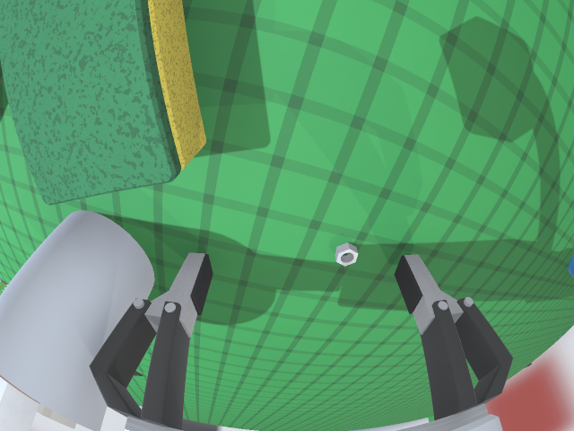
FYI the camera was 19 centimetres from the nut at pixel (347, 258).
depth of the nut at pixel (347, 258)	19 centimetres.
